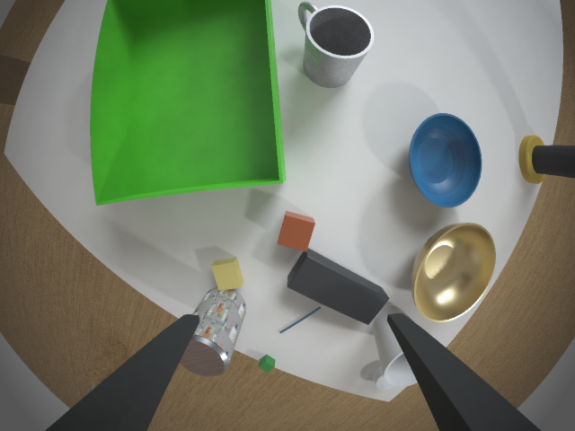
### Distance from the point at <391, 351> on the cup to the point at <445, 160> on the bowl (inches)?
10.5

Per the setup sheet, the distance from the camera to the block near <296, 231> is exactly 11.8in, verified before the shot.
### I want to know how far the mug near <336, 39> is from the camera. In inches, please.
10.1

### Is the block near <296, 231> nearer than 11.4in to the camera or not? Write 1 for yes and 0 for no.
0

